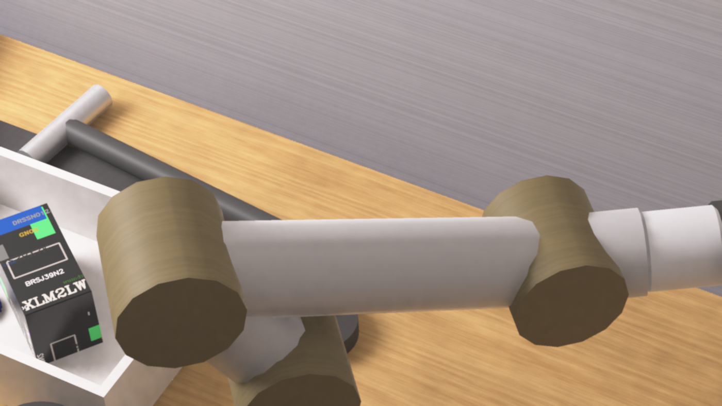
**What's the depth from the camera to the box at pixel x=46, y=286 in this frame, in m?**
1.57 m

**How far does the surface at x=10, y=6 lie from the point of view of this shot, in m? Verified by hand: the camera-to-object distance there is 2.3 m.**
2.3 m

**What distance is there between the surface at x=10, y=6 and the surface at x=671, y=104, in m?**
0.89 m

